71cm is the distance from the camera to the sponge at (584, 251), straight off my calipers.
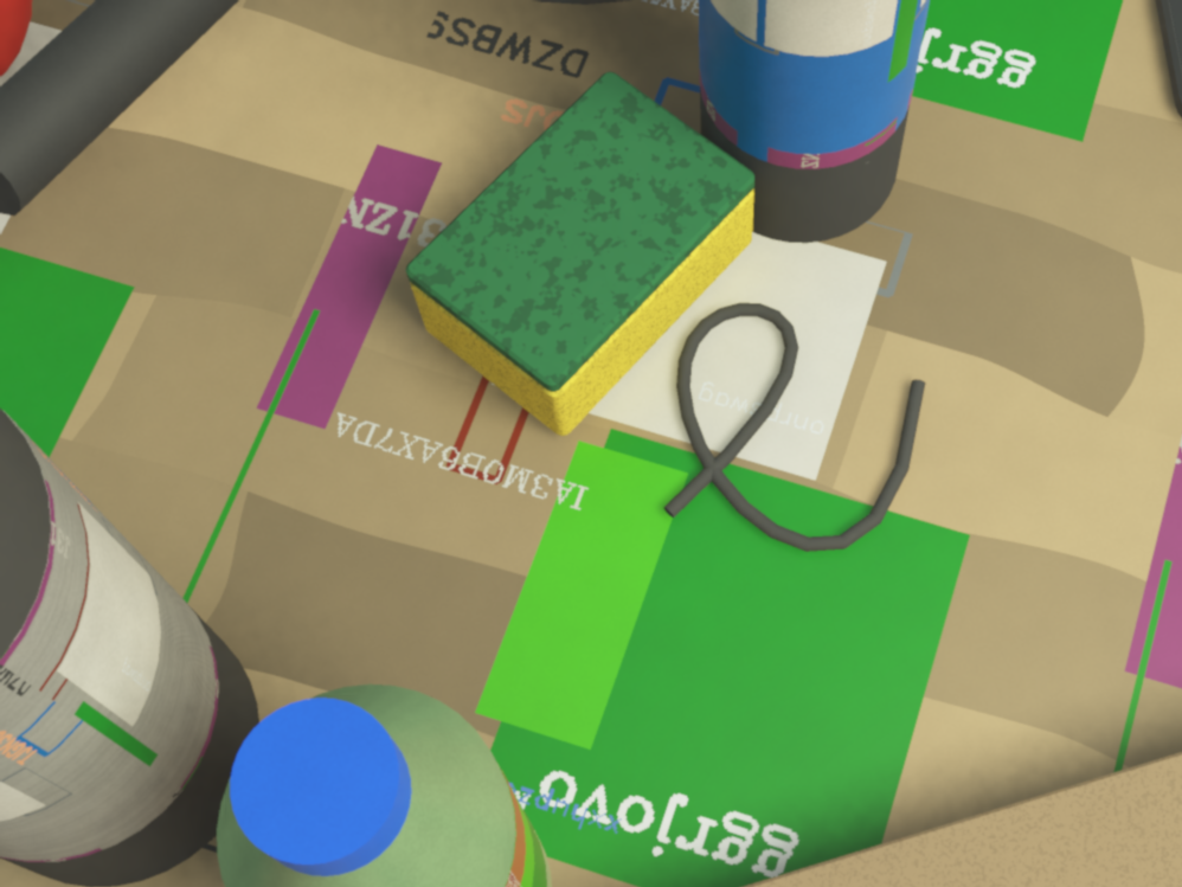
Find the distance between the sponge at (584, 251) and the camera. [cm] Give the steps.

Distance from the camera: about 71.0 cm (your figure)
No estimate is needed, so the answer is 71.0 cm.
